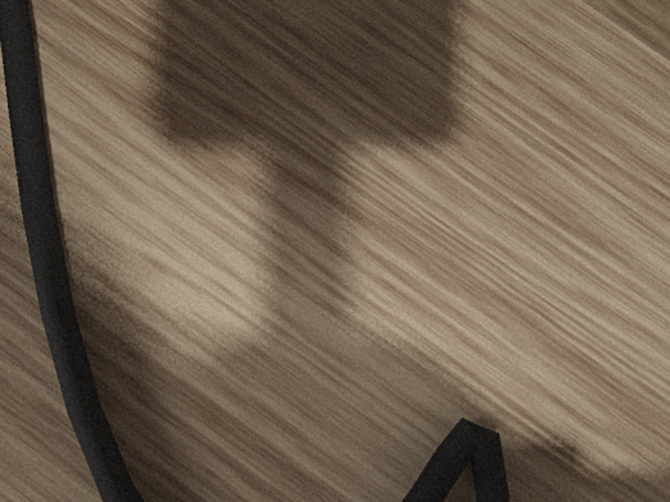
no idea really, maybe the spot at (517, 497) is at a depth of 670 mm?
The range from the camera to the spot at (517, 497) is 139 mm.
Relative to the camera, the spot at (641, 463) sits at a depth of 140 mm.
